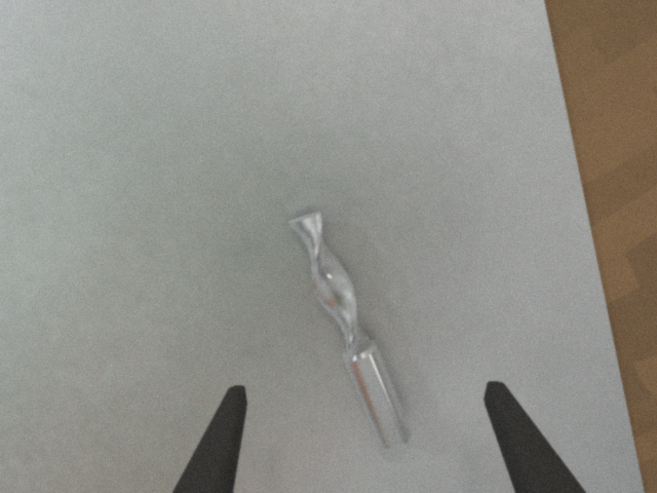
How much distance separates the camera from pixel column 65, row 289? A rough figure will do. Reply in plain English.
I'd estimate 17 cm.

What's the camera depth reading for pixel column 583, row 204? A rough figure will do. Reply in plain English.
16 cm.

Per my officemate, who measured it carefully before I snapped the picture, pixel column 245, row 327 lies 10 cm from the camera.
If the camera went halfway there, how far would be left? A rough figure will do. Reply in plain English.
That comes to 5 cm.

